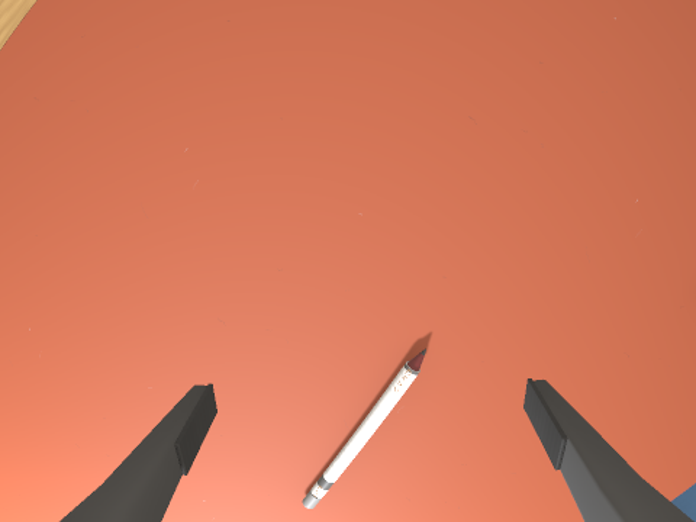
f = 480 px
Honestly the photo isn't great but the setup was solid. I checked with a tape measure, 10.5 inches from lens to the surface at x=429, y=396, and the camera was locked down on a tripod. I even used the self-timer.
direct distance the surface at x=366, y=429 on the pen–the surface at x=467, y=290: 3.9 inches
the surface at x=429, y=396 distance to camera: 10.5 inches
